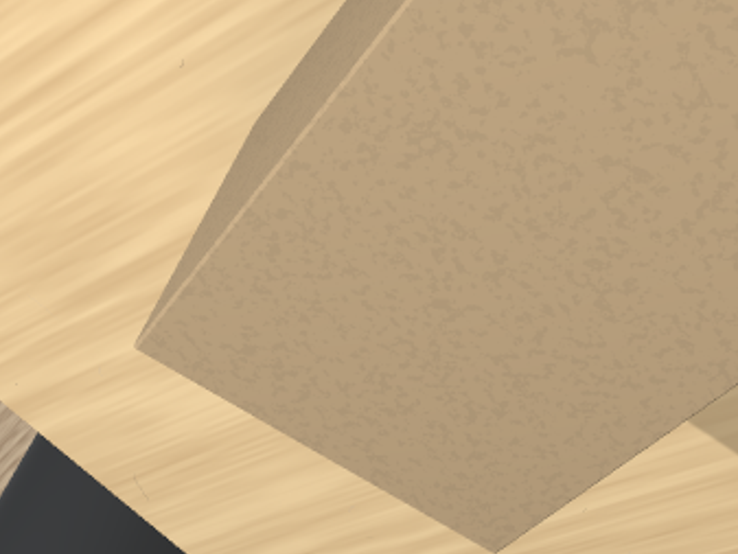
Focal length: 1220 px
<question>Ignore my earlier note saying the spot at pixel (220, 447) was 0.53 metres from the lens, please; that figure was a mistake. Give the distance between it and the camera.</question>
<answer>0.437 metres</answer>
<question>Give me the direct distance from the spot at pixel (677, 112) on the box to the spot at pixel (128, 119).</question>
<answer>0.189 metres</answer>
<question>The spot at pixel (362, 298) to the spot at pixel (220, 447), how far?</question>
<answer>0.205 metres</answer>
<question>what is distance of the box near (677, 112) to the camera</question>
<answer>0.201 metres</answer>
